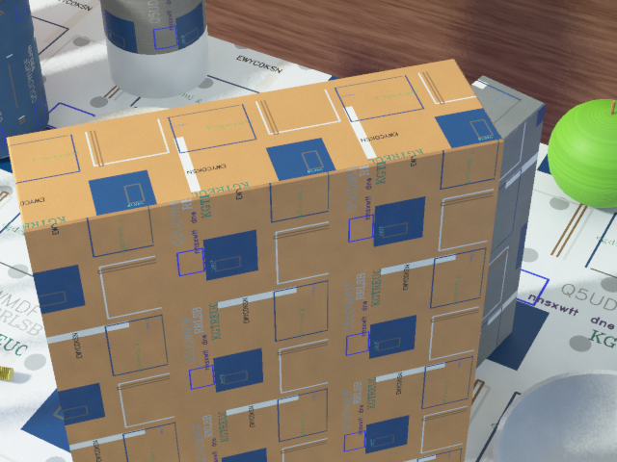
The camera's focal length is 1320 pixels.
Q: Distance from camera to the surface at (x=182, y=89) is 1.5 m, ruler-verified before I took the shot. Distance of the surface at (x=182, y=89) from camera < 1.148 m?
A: no
